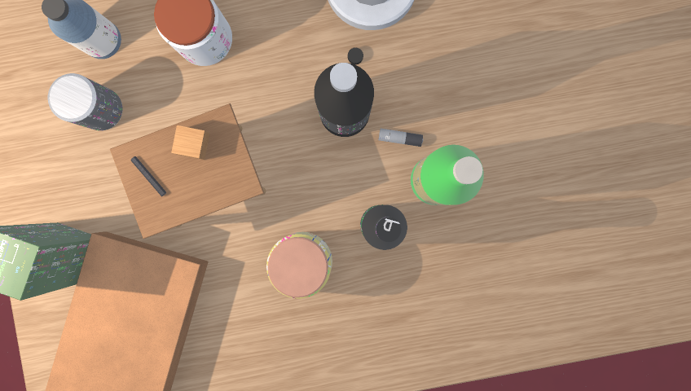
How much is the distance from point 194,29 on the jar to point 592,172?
61.9 cm
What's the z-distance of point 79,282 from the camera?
102.5 cm
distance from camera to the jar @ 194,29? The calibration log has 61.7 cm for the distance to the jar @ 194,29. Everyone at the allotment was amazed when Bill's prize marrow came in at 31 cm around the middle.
61.7 cm
